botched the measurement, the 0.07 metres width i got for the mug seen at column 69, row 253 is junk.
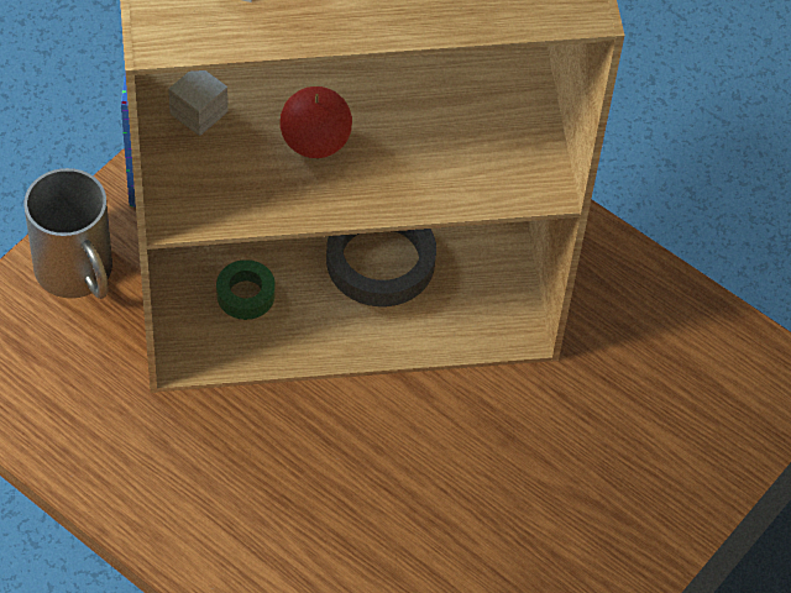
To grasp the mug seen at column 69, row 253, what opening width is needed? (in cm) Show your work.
Distance ≈ 220.5 cm
Edges: (28, 238), (108, 230)
Span in pixels = √((108 - 28)² + (238 - 230)²) = 80 px
Focal length ≈ 2330 px
Physical span = distance · span in pixels / focal length = 220.5 · 80 / 2330 = 7.6 cm
